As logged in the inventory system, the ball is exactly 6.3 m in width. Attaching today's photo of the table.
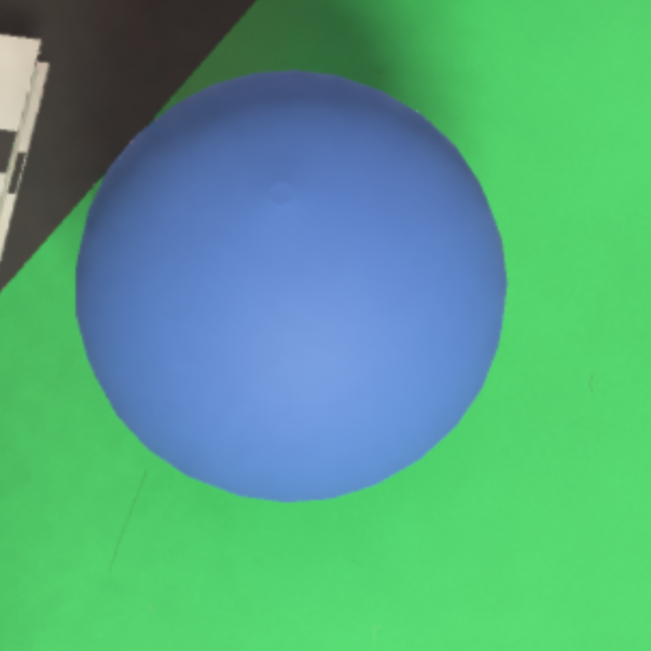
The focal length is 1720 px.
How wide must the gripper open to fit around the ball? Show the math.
6.3 m can't be right, so I'll go by the picture.
Depth ≈ 25.4 cm
Opposite edges: (76, 286), (505, 286)
Span in pixels = 505 - 76 = 429 px
Real span = depth · span in pixels / focal length = 25.4 · 429 / 1720 = 6.3 cm
